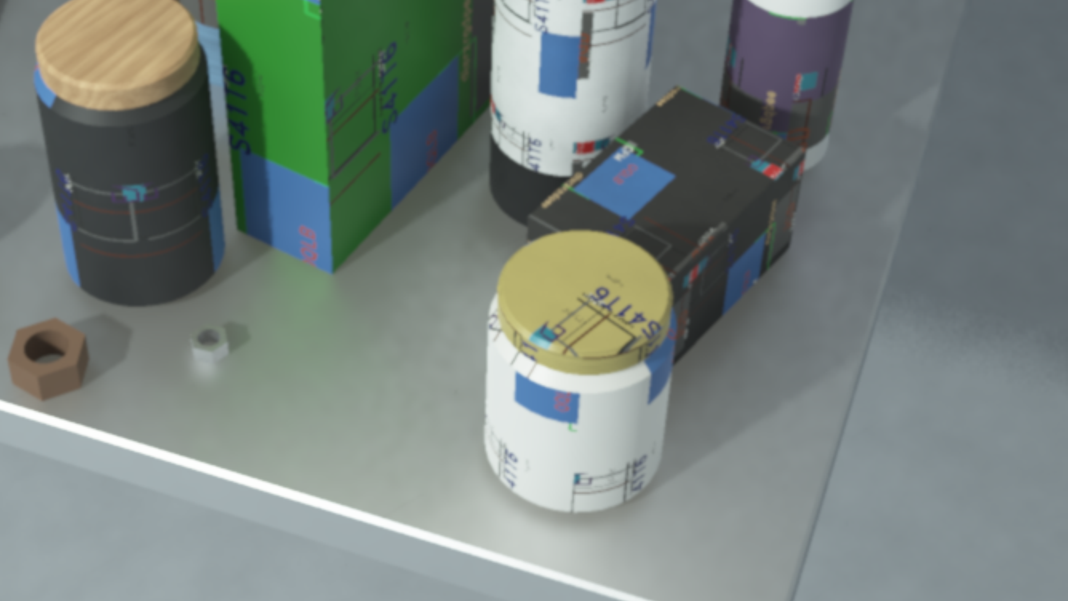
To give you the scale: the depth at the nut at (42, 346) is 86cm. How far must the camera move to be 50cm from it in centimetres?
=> 36cm
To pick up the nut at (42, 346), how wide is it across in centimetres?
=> 3.3cm
